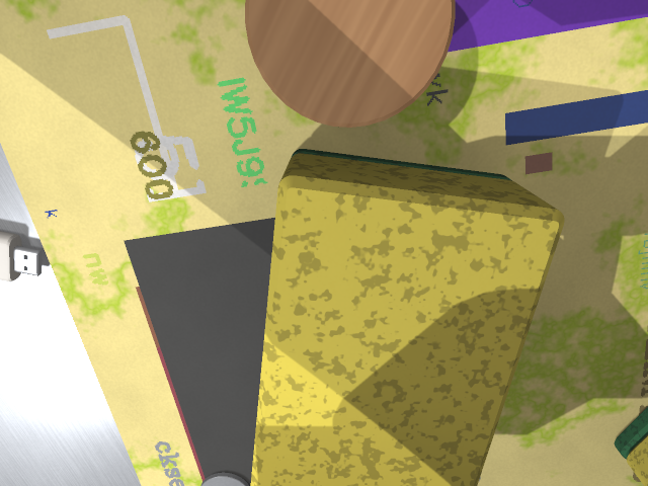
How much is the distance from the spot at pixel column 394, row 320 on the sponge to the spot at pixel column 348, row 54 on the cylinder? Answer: approximately 5.6 centimeters
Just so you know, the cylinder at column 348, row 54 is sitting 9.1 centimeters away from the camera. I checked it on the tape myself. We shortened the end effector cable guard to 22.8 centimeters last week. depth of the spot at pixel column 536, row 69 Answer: approximately 12.5 centimeters
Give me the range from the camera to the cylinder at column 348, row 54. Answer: 9.1 centimeters
